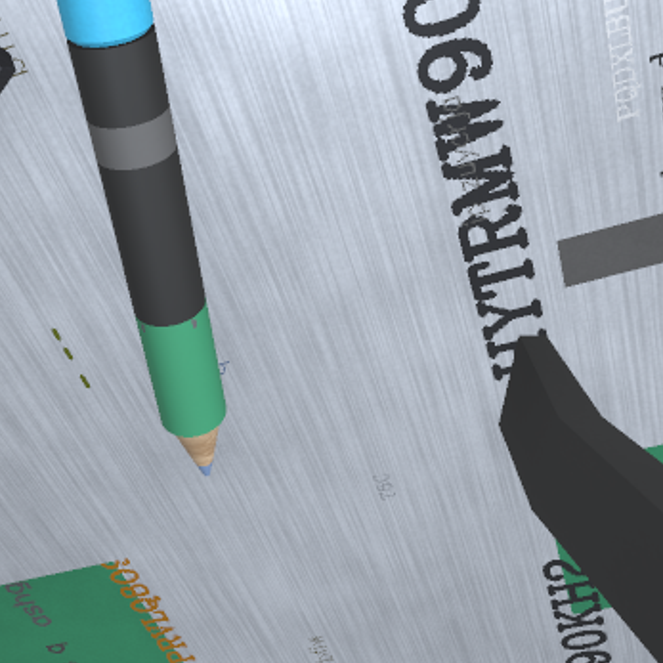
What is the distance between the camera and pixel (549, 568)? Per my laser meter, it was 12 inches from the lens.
12 inches

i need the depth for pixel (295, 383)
About 9.6 inches

